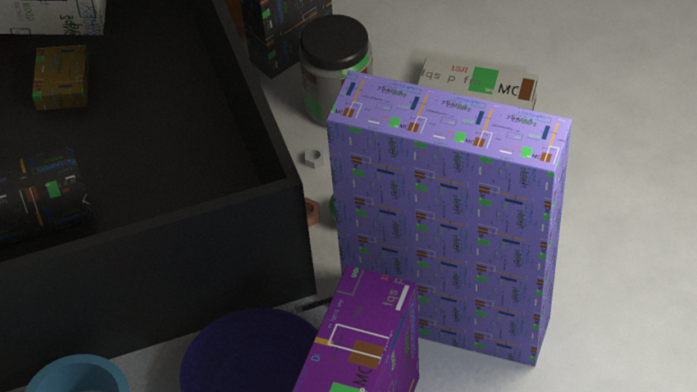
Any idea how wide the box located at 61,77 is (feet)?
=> about 0.2 ft
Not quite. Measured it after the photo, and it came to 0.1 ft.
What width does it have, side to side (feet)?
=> 0.1 ft
